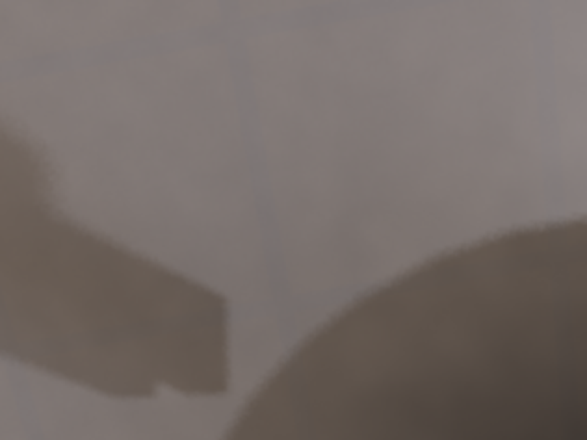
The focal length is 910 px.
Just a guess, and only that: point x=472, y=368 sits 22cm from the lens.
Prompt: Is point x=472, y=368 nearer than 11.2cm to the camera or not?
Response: No

